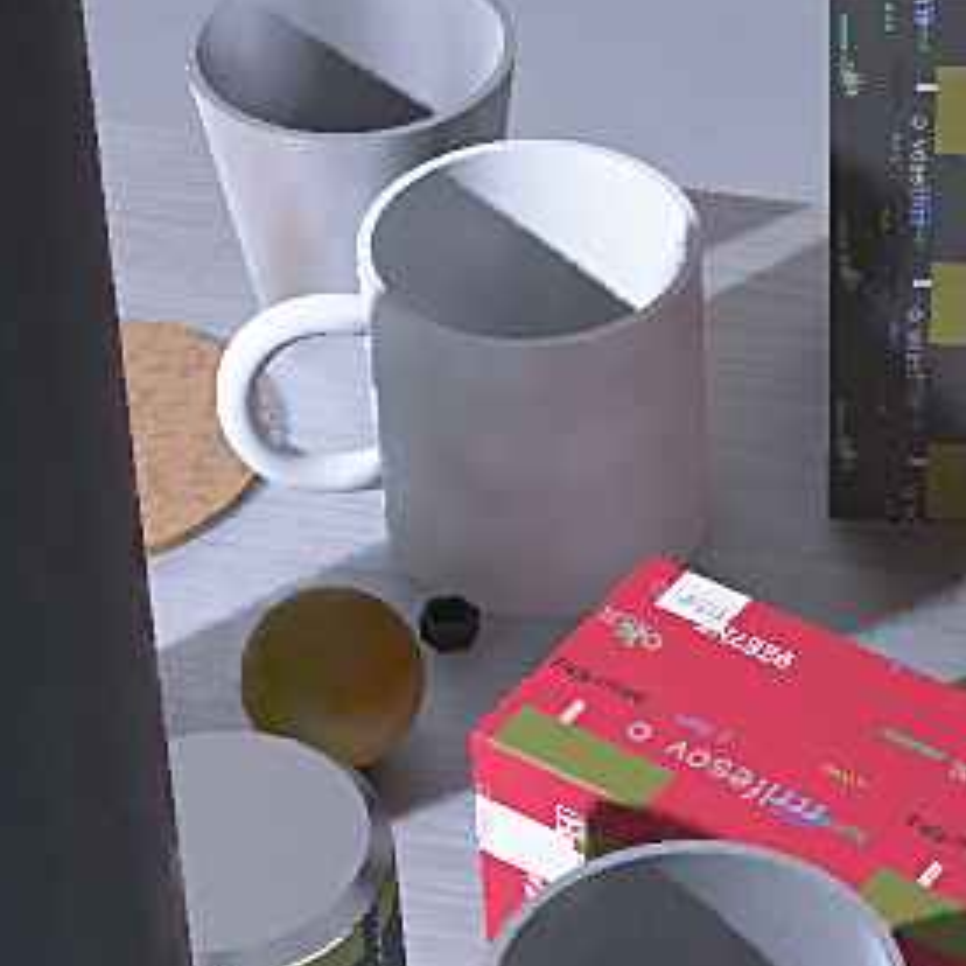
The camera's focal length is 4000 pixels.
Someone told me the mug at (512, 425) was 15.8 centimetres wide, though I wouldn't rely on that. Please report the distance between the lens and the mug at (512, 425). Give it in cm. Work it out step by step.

Actual size ≈ 11.4 cm
Edges: (218, 378), (701, 378)
Size in pixels = 701 − 218 = 483 px
Distance from the camera = focal length × actual size / size in pixels = 4000 × 11.4 / 483 = 94.4 cm
